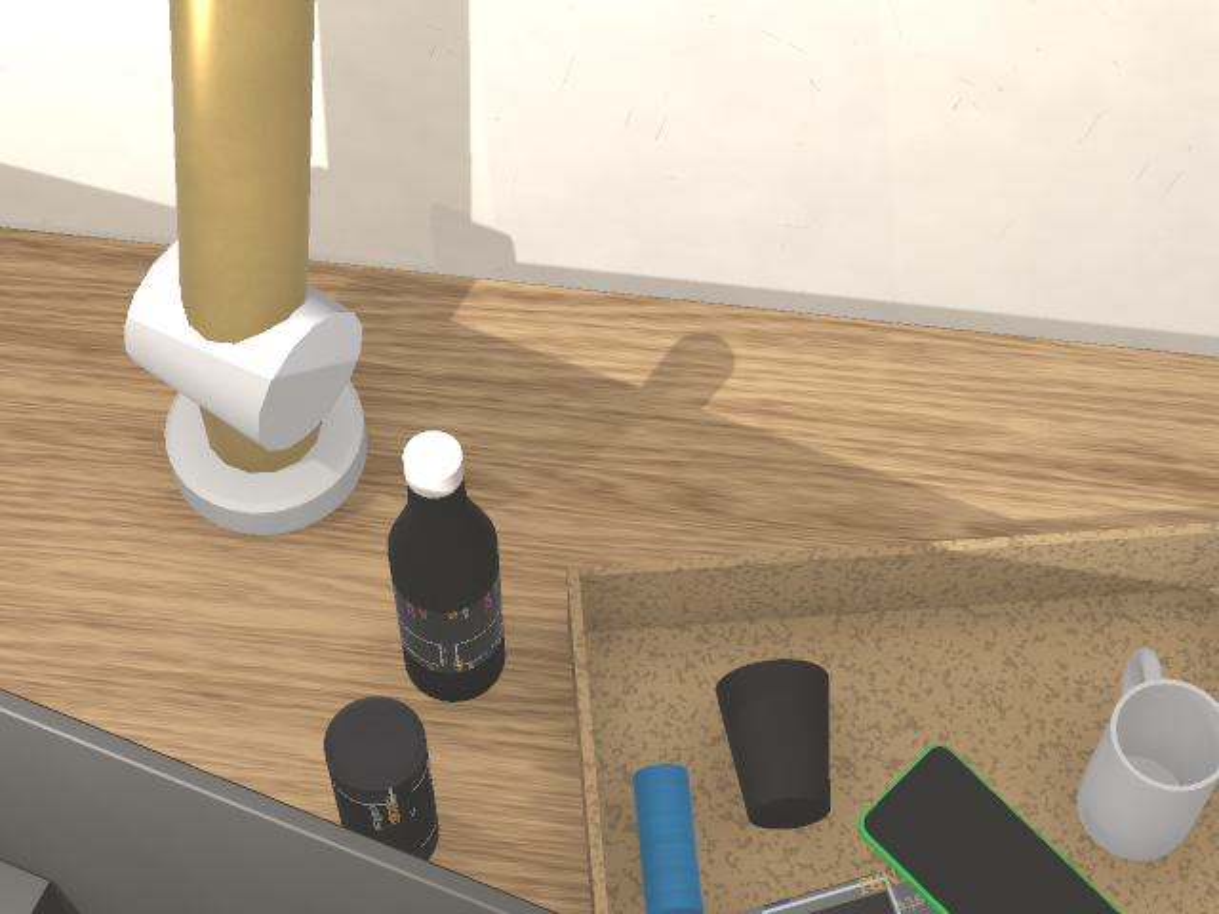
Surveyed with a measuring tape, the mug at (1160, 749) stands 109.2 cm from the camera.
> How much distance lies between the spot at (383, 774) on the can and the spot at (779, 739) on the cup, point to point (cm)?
19
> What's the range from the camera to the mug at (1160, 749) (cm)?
109.2
